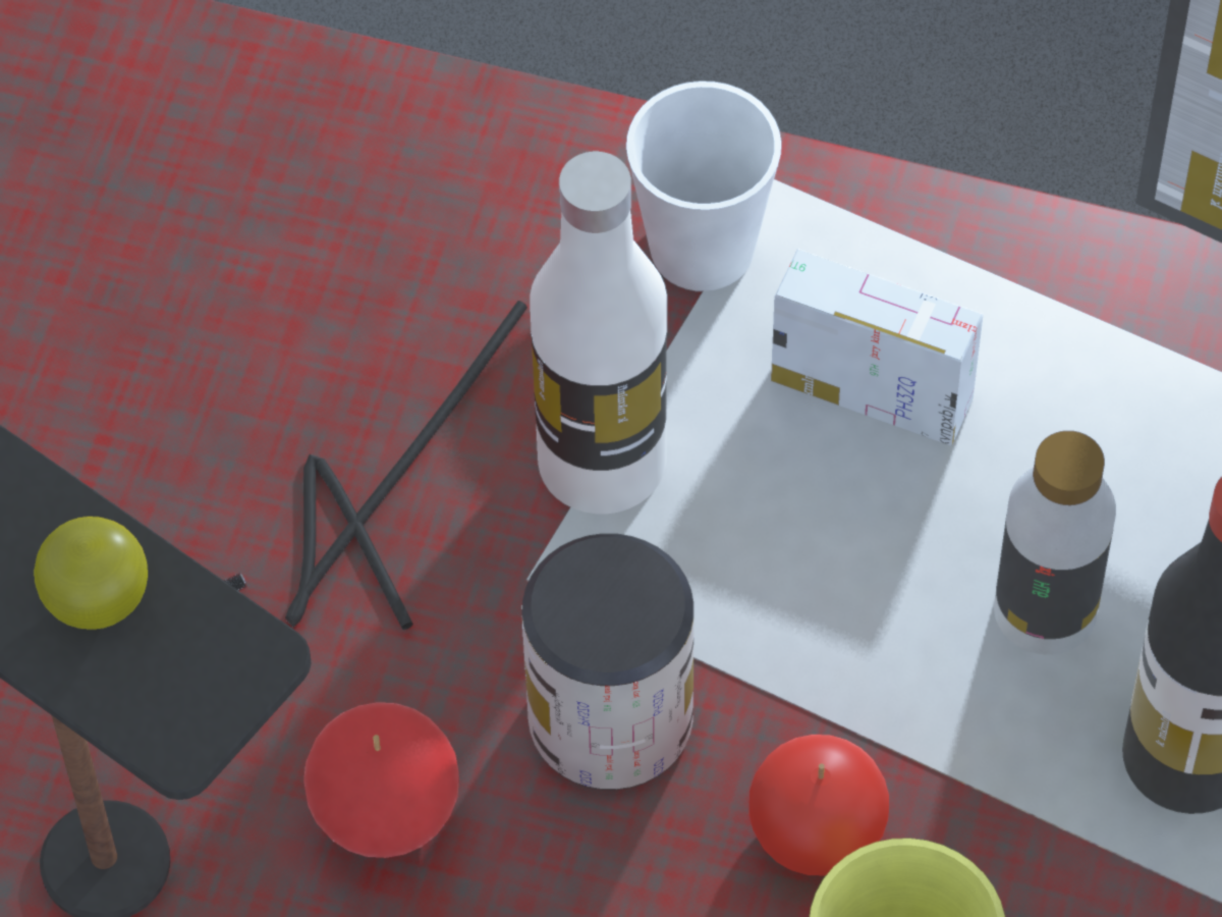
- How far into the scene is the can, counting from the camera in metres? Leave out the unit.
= 1.81
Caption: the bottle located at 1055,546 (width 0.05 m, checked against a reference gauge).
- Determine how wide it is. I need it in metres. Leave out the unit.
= 0.05
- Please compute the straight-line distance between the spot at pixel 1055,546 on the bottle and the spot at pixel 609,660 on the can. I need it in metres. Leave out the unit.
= 0.22
